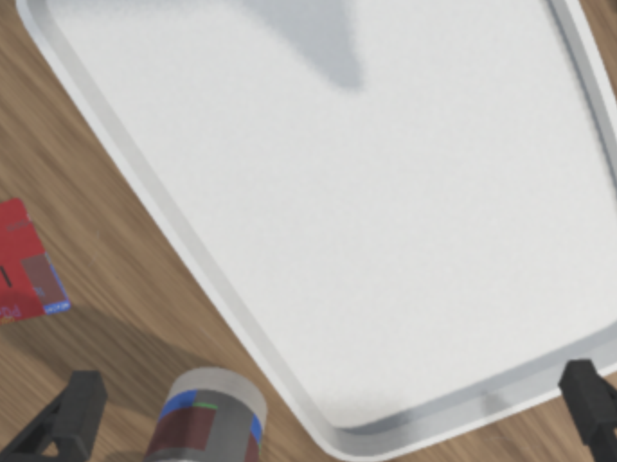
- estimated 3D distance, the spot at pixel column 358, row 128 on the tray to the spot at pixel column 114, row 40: 8.8 centimetres
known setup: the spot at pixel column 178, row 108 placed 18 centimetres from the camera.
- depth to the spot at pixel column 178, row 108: 18 centimetres
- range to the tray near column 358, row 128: 17.9 centimetres
